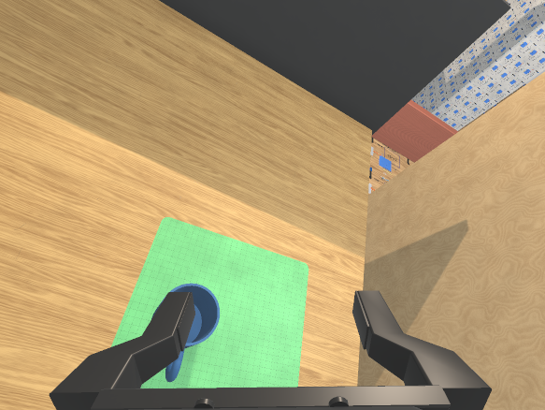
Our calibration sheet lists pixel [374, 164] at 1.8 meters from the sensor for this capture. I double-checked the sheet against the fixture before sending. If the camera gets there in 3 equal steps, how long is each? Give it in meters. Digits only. 0.6
